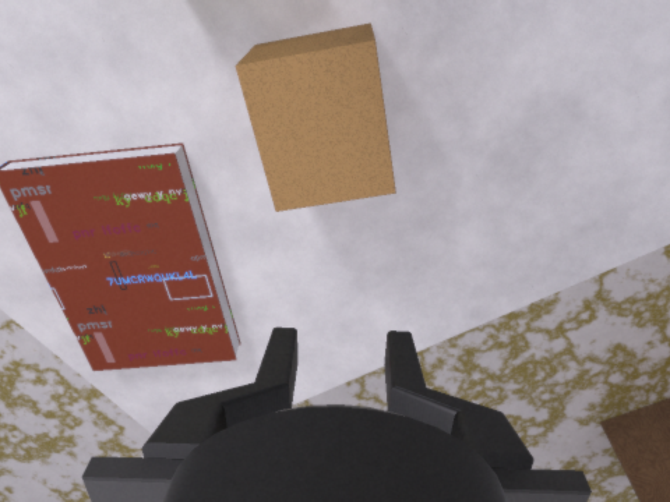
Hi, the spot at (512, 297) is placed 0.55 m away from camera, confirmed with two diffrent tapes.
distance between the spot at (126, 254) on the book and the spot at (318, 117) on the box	0.259 m
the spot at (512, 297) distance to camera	0.55 m
